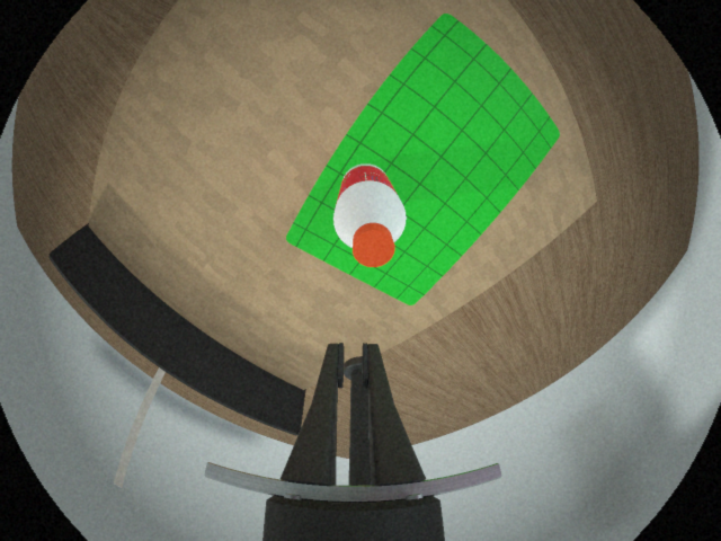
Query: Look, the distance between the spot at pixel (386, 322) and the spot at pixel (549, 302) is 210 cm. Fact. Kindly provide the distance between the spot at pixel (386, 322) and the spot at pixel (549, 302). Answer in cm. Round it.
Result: 210
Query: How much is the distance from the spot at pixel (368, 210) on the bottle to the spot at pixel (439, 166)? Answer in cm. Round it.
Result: 18
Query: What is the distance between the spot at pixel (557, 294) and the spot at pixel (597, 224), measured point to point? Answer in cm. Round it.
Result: 74
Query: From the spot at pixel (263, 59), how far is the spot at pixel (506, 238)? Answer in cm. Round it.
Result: 47
